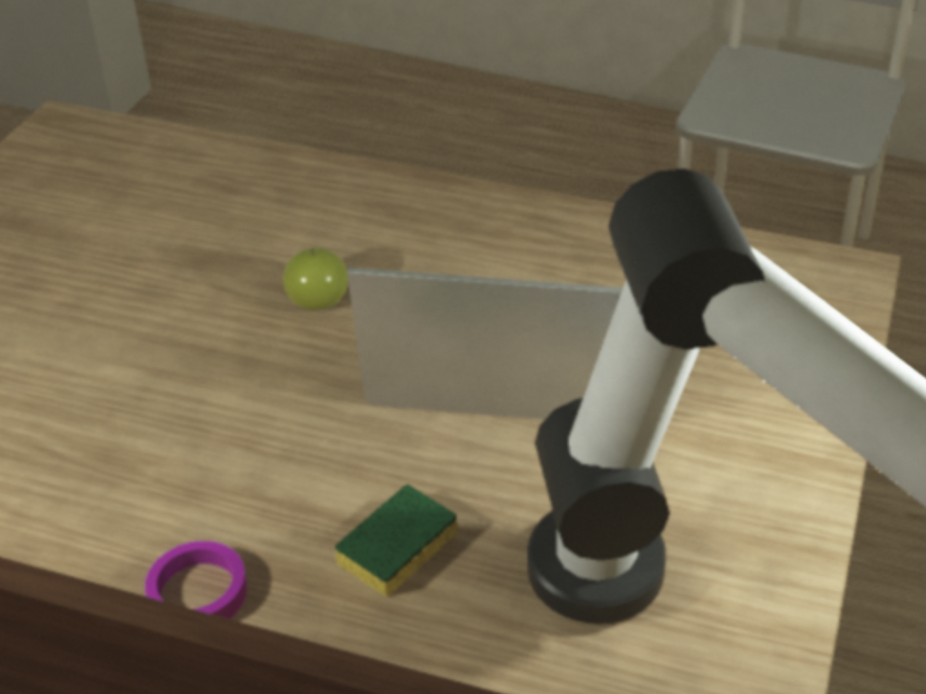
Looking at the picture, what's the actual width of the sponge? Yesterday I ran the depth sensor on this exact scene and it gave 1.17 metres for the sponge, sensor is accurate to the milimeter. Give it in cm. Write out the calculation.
Distance from the camera = 117.0 cm, as given
Opposite edges: (374, 513), (421, 564)
Size in pixels = sqrt((421 - 374)^2 + (564 - 513)^2) = 69 px
Focal length: about 1380 px
Physical size = distance from the camera * size in pixels / focal length = 117.0 * 69 / 1380 = 5.8 cm
